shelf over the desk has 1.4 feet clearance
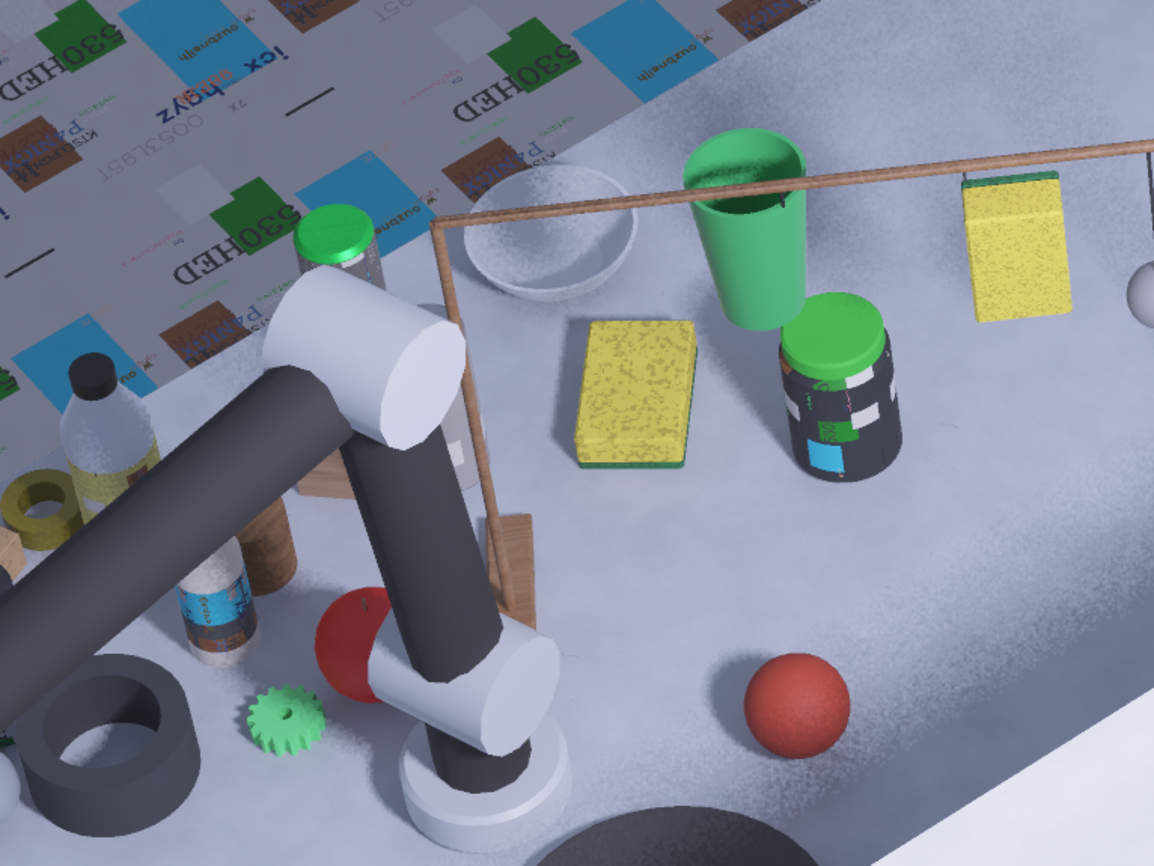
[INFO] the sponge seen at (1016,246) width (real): 0.2 feet
